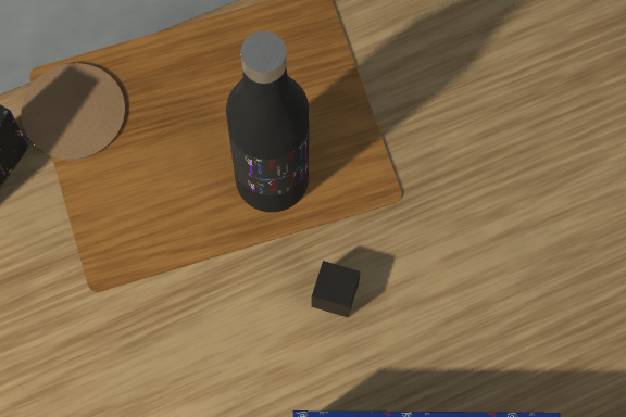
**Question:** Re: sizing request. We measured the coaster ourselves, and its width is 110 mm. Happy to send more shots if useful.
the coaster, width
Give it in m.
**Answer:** 0.11 m

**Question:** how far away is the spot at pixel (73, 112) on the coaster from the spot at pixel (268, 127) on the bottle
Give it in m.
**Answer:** 0.308 m

